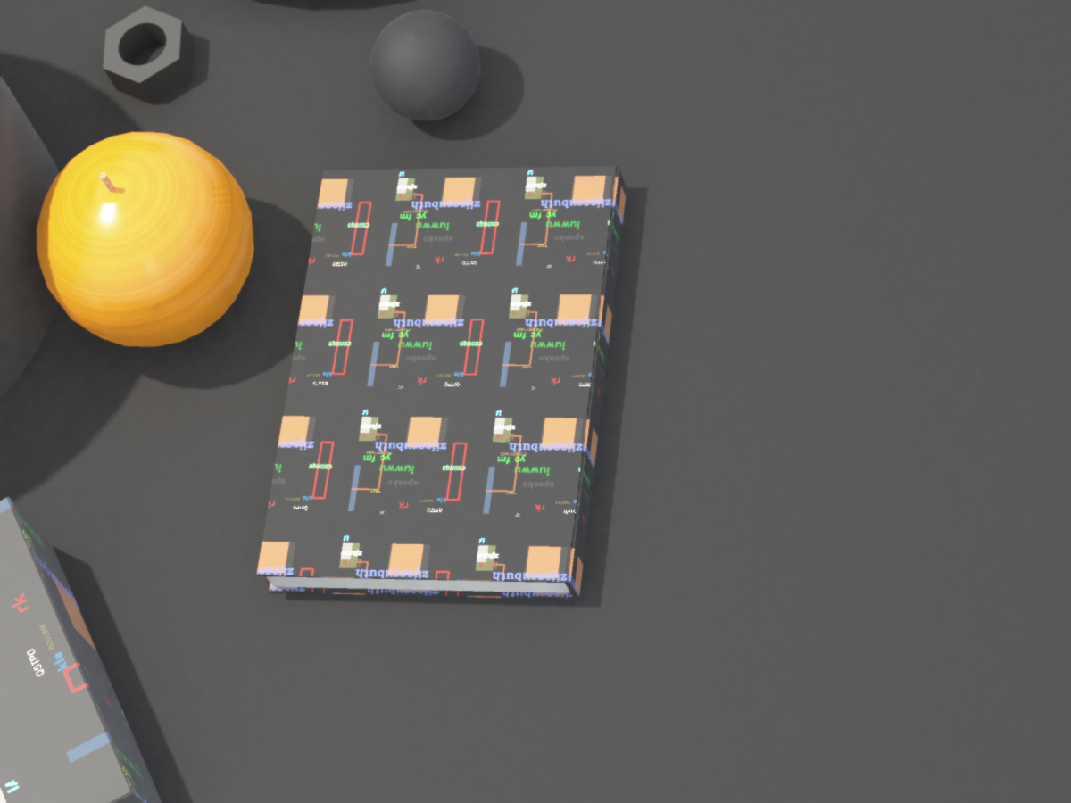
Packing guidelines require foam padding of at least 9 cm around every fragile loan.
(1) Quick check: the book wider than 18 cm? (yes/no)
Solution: No.
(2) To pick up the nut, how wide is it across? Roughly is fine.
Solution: 4 cm.
